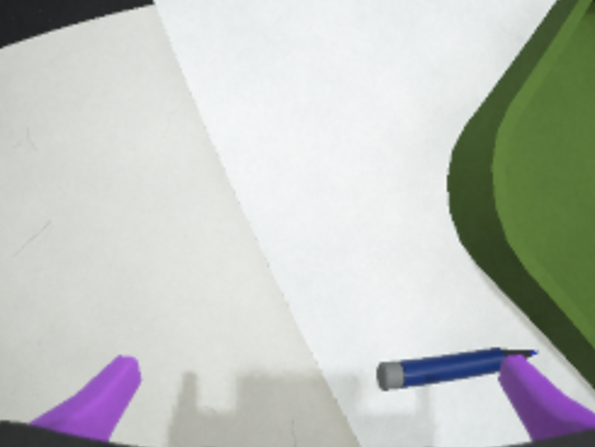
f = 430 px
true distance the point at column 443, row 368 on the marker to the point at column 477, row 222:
7.6 centimeters
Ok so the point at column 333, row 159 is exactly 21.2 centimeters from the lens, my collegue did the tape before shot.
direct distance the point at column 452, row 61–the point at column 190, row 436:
24.9 centimeters
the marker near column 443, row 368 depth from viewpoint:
20.2 centimeters
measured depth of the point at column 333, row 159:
21.2 centimeters
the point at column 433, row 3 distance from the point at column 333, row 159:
11.7 centimeters
